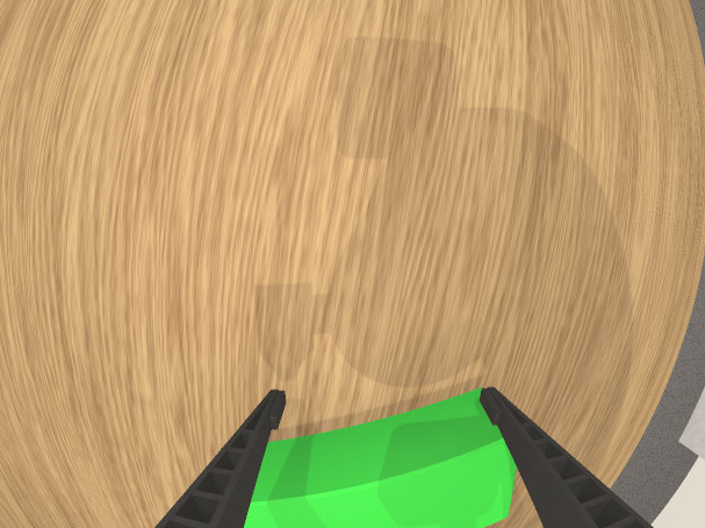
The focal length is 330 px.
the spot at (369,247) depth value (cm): 11
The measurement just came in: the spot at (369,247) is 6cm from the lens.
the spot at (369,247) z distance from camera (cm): 6
